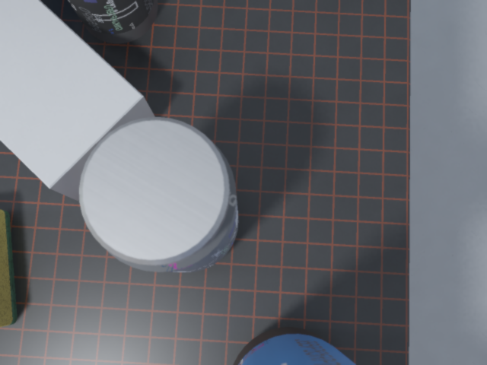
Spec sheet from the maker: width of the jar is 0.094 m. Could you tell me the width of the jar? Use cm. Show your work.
Physical size ~ 9.4 cm (given)
There's nothing to calculate: the width is 9.4 cm.
